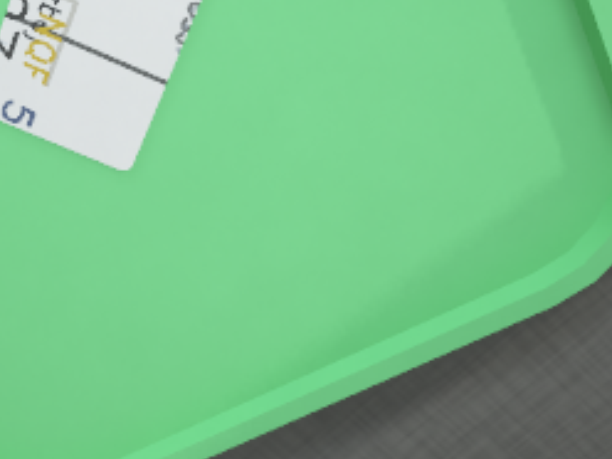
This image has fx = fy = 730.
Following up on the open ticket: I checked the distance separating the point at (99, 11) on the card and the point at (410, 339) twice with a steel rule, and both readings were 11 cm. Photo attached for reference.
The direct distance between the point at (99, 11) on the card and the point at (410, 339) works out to 11 cm.
